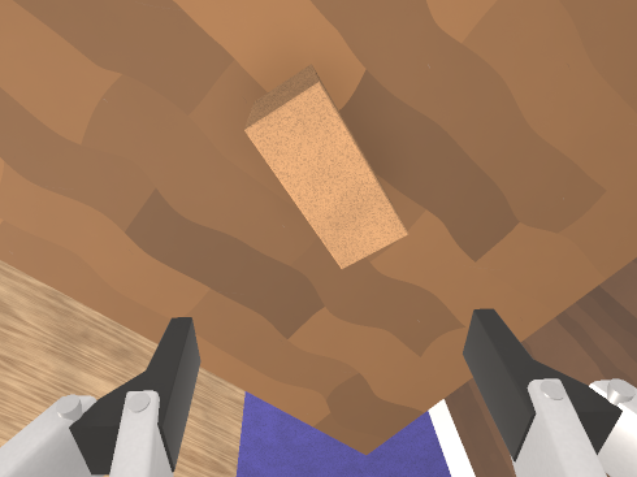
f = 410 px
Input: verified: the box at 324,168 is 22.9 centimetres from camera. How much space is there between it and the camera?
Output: 22.9 centimetres
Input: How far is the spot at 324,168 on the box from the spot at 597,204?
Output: 25.2 centimetres
